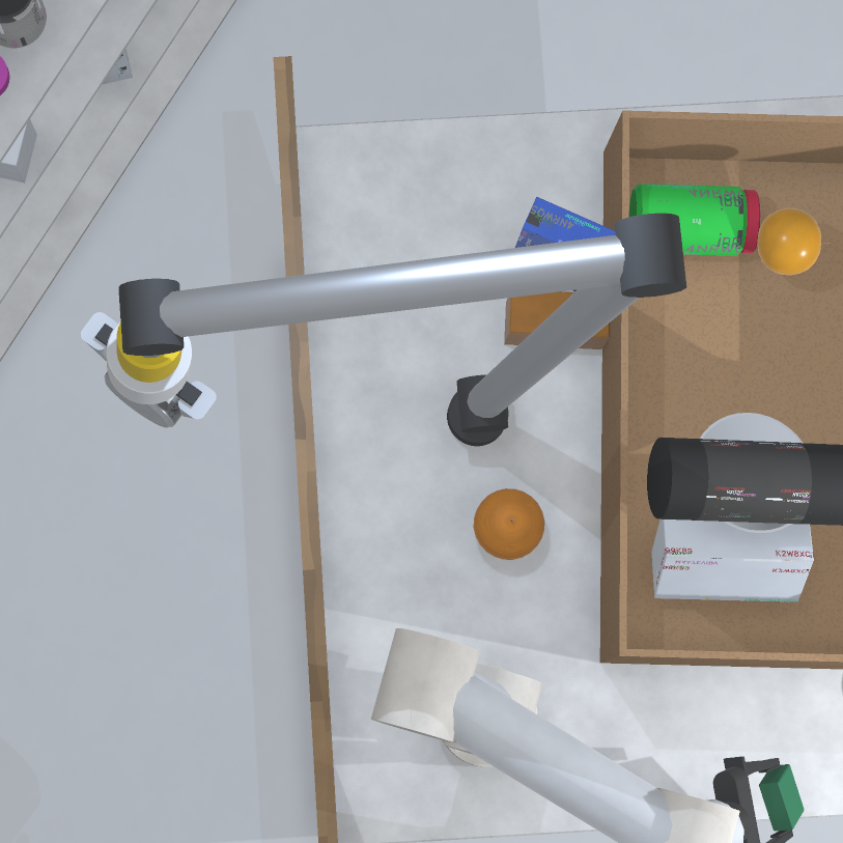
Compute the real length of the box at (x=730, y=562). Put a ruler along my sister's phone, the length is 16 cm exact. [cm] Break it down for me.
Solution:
Distance from the camera ≈ 251.2 cm
Edge pixels: (652, 558), (812, 562)
Apparent span = √((812 - 652)² + (562 - 558)²) = 160 px
Focal length ≈ 2270 px
Actual span = distance from the camera × apparent span / focal length = 251.2 × 160 / 2270 = 17.7 cm
